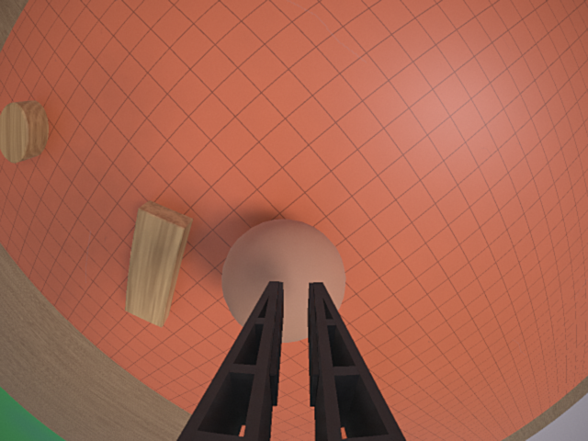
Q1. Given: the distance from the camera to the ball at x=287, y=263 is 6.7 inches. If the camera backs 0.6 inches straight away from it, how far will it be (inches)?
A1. 7.3

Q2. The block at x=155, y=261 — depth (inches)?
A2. 9.2

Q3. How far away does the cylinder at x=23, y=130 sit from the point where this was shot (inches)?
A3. 7

